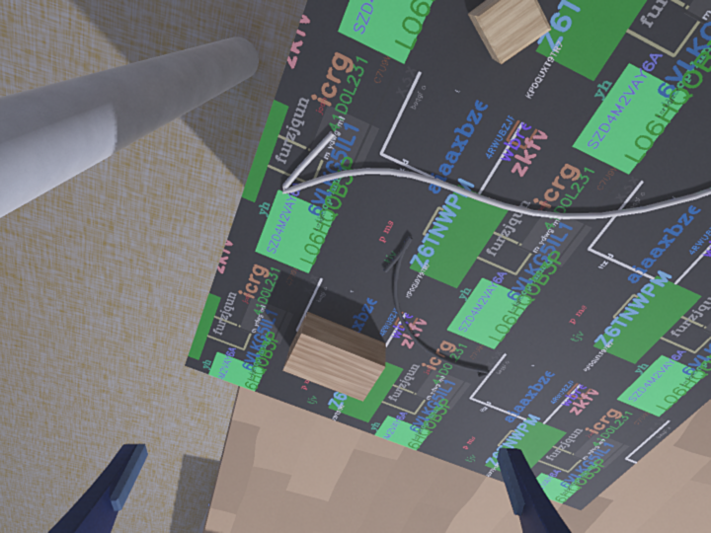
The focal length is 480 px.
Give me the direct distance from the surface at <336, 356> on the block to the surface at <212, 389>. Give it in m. approx. 1.399 meters
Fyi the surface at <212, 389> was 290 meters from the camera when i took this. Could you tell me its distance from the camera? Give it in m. I think there's been a mix-up: it looks like 1.619 meters, not 290 meters.
